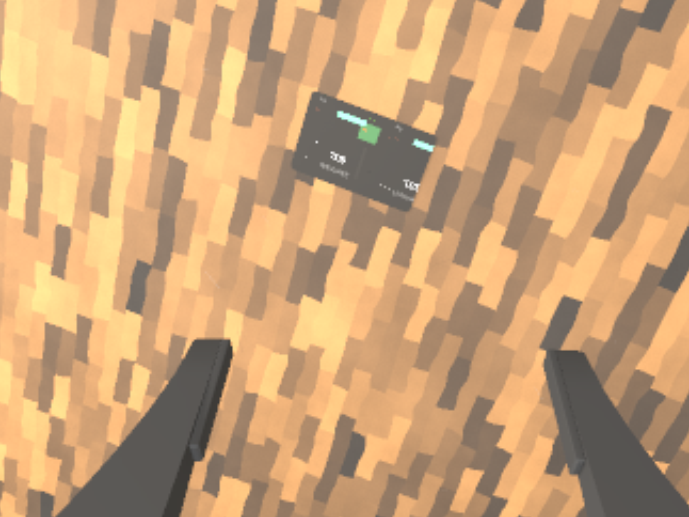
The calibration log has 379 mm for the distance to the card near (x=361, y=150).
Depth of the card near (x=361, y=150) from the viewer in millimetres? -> 379 mm
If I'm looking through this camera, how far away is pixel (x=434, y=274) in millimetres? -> 396 mm
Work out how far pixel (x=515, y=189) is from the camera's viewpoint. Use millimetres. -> 366 mm
